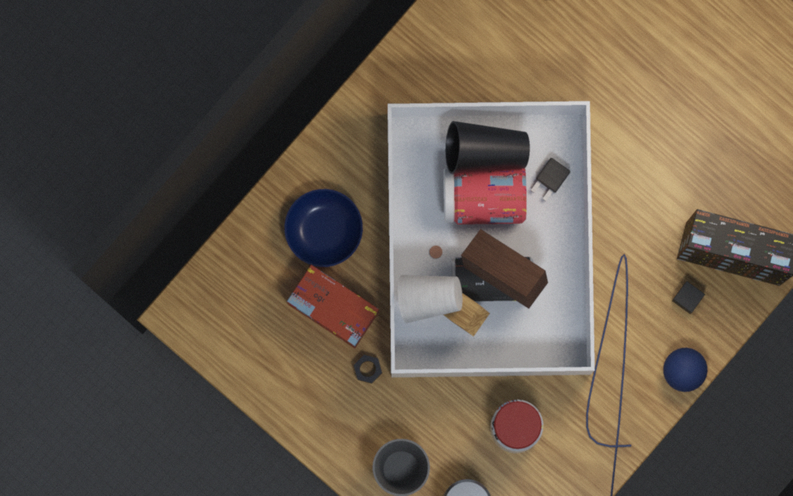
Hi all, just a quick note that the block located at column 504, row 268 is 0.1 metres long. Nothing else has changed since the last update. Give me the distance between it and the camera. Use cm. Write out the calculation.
True size = 10.0 cm (as stated)
Opposite edges: (468, 245), (541, 292)
Apparent size = √((541 - 468)² + (292 - 245)²) = 87 px
Focal length ≈ 3700 px
Distance from the camera = focal length · true size / apparent size = 3700 · 10.0 / 87 = 425.3 cm
